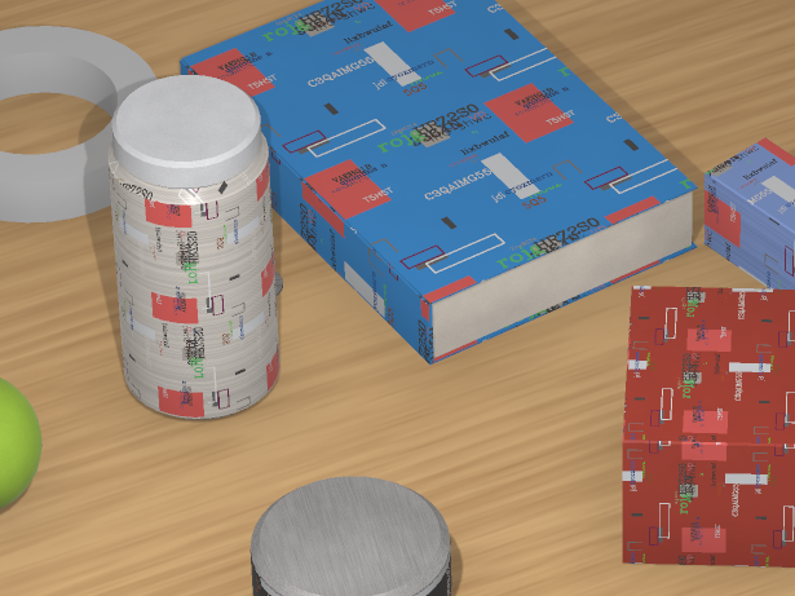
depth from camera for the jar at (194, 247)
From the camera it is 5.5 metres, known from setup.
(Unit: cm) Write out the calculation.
Distance from the camera ≈ 550.0 cm, as given
No estimate is needed, so the answer is 550.0 cm.
